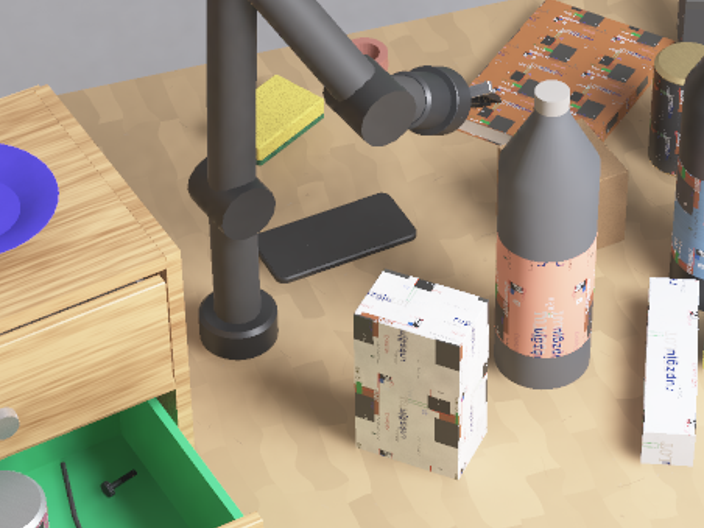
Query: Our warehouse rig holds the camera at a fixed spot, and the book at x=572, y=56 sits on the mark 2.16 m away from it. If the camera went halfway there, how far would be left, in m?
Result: 1.08 m.
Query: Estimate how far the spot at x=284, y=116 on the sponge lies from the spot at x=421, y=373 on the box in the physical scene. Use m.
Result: 0.35 m.
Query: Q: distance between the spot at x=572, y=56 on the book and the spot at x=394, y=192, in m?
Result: 0.19 m.
